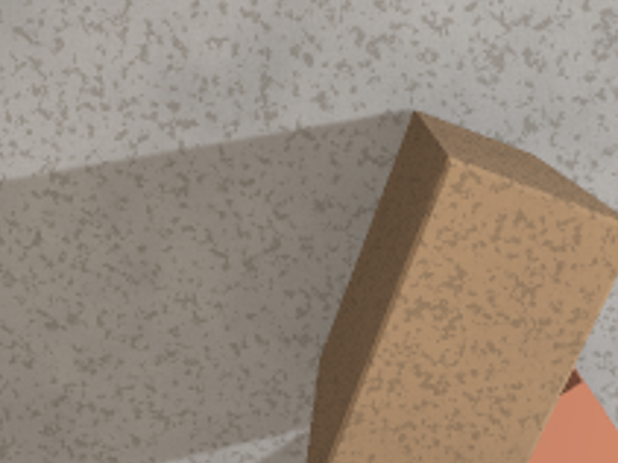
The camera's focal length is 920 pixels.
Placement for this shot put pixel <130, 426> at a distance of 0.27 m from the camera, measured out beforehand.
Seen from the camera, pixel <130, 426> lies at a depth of 0.27 m.
